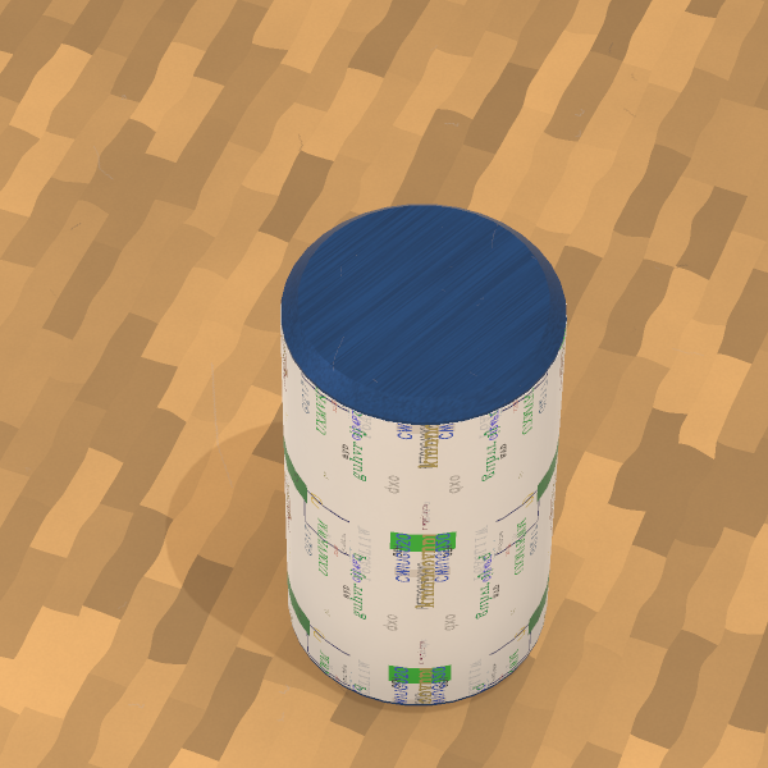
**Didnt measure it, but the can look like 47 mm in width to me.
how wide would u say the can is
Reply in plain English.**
Around 65 mm across.

